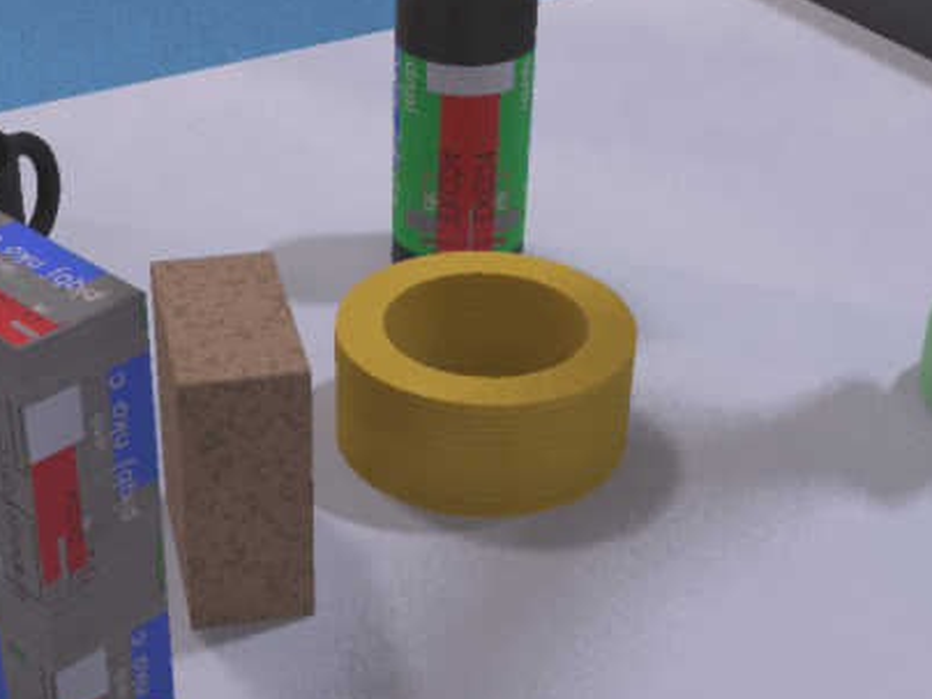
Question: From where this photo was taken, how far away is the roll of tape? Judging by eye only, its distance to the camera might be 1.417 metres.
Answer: About 0.647 metres

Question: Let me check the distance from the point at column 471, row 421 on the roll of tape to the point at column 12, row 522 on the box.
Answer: About 0.233 metres

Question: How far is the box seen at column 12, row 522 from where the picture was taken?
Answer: About 0.452 metres

